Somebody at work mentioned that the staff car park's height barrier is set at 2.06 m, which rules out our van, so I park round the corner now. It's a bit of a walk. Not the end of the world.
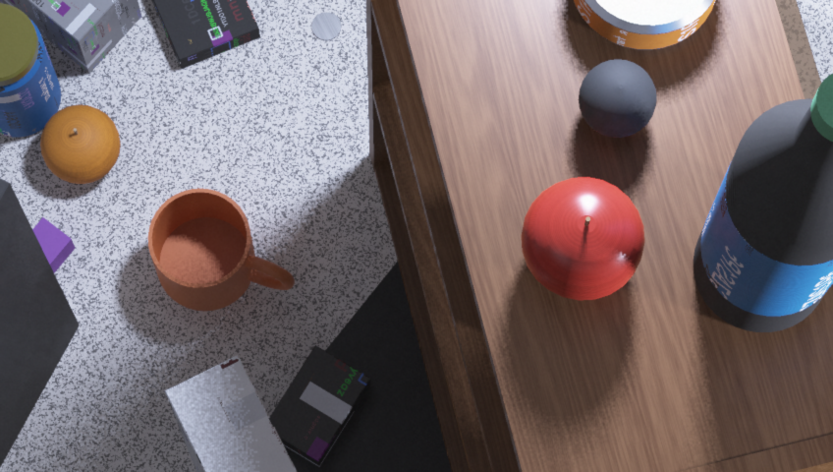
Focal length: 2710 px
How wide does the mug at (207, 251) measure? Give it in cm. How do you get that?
Depth ≈ 206.5 cm
Opposite edges: (166, 292), (249, 228)
Span in the image = √((249 - 166)² + (292 - 228)²) = 105 px
Actual span = depth × span in the image / focal length = 206.5 × 105 / 2710 = 8.0 cm
